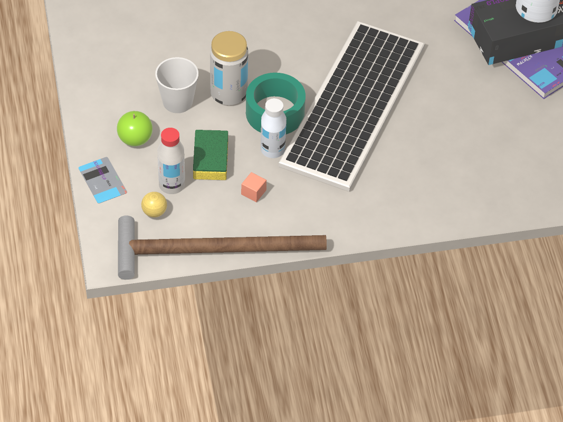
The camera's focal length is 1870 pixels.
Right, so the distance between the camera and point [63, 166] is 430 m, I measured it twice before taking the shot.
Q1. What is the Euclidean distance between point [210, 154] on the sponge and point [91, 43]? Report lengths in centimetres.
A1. 35 cm.

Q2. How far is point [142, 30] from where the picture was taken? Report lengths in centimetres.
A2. 336 cm.

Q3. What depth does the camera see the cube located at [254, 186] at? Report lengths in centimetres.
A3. 311 cm.

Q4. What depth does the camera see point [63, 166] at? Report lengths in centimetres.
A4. That 430 m doesn't fit this picture. I'd estimate 426 cm.

